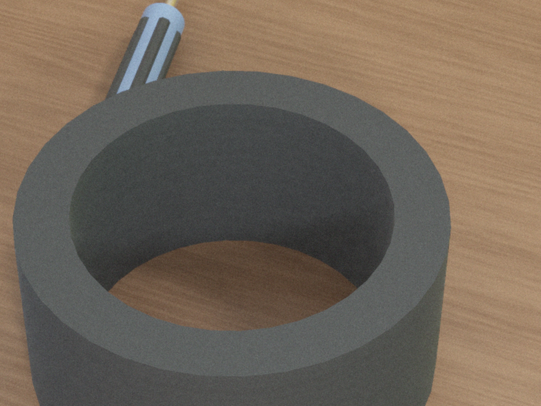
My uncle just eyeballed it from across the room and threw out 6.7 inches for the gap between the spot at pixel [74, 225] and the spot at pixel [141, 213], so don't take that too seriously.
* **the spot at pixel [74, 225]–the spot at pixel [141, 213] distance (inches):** 1.4
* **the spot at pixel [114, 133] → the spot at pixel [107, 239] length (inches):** 1.2
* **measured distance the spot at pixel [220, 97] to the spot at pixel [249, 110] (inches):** 0.3
